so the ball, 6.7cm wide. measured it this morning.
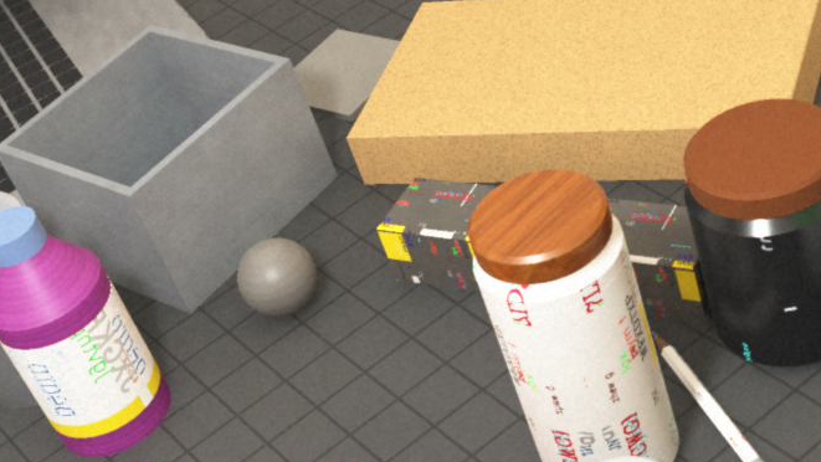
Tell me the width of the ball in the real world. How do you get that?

True size = 6.7 cm, as given
No estimate is needed, so the answer is 6.7 cm.
